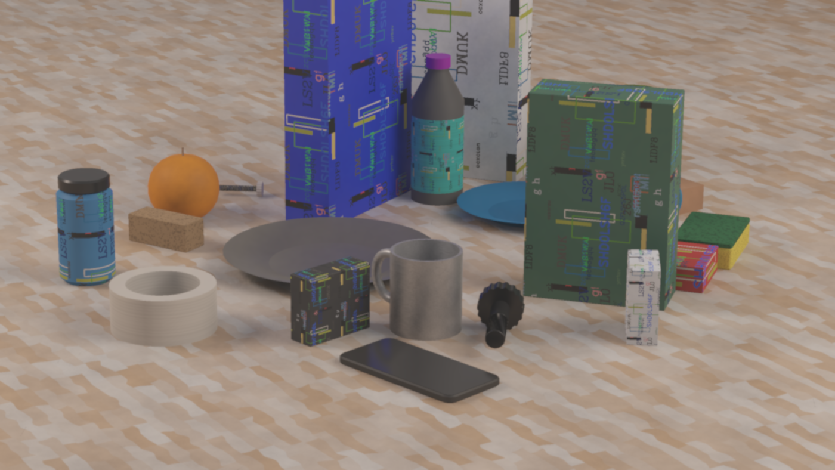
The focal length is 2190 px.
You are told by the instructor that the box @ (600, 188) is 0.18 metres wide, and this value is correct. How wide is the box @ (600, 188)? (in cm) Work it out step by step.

Physical size ≈ 18.0 cm (your figure)
There's nothing to calculate: the width is 18.0 cm.
